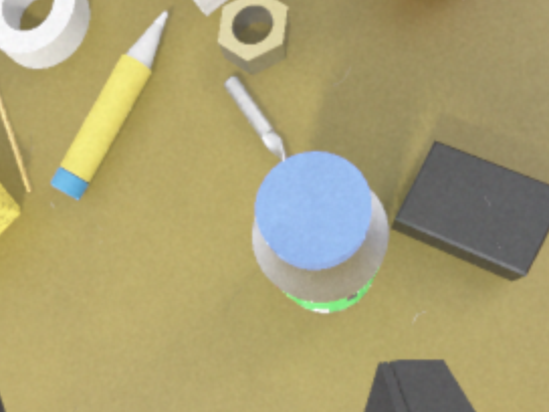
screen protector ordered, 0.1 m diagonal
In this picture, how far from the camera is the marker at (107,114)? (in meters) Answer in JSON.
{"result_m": 0.3}

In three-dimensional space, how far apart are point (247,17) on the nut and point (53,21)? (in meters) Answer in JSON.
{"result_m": 0.1}

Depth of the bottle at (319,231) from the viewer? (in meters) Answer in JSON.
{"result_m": 0.16}

